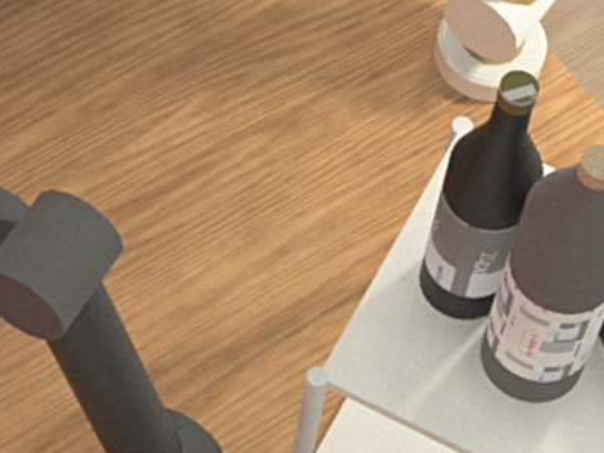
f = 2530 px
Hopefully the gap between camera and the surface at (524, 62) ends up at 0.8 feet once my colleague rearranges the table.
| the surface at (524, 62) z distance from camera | 8.3 feet |
